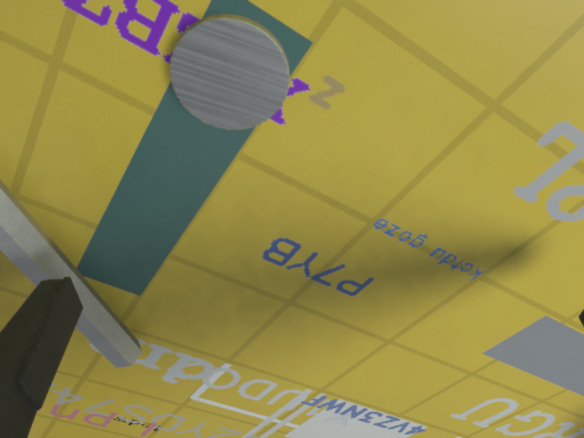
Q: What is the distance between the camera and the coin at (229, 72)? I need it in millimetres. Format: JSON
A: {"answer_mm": 77}
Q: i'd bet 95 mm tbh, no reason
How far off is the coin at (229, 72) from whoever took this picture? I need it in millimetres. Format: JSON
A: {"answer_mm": 77}
